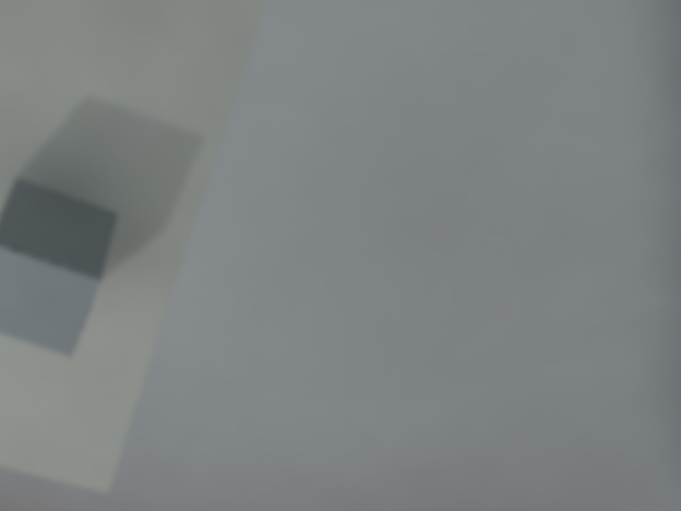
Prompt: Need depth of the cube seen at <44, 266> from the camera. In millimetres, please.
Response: 384 mm.

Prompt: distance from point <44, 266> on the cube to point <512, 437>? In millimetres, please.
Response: 288 mm.

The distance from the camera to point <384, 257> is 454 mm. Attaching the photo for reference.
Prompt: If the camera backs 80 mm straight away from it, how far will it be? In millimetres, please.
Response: 534 mm.

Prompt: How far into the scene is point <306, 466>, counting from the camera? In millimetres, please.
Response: 545 mm.

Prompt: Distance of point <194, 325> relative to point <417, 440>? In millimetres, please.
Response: 149 mm.

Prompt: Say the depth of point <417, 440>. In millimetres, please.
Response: 536 mm.

